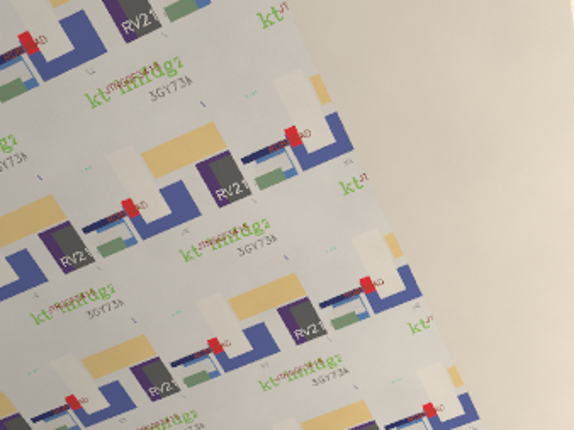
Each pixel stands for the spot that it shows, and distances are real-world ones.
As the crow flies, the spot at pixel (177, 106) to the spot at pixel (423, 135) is 9.3 cm.
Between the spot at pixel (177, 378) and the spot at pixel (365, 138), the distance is 13.6 cm.
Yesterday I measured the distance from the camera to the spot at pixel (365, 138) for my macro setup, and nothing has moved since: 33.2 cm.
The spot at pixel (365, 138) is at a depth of 33.2 cm.
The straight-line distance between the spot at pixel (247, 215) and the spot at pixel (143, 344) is 7.6 cm.
